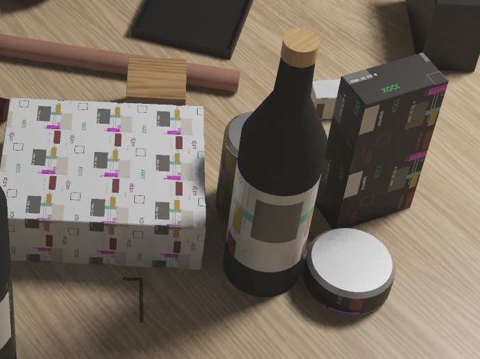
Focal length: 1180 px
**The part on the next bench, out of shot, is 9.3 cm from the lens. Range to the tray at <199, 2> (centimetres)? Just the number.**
146.2

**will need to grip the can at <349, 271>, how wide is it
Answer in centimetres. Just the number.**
8.3

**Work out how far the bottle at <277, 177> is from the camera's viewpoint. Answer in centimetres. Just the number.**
102.6

